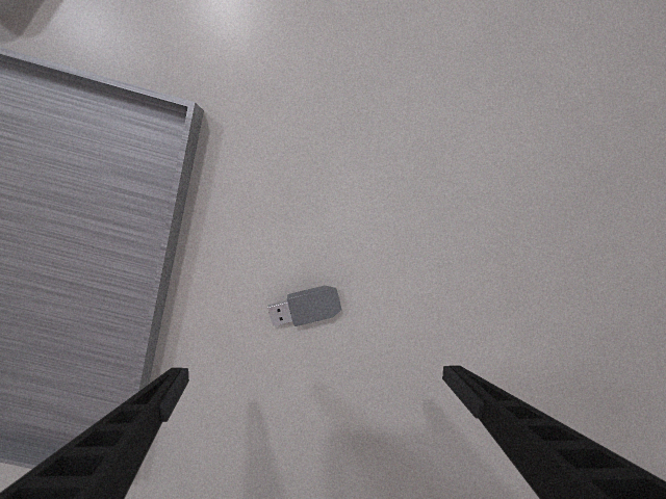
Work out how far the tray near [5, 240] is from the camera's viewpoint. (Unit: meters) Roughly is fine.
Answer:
0.14 metres
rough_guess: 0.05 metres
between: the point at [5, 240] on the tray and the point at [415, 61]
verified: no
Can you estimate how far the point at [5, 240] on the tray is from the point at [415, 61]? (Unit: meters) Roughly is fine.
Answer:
0.24 metres
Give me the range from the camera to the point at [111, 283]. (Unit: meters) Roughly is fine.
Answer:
0.16 metres
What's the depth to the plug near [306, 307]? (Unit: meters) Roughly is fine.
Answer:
0.17 metres
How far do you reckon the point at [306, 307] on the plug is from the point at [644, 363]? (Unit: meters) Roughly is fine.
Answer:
0.21 metres
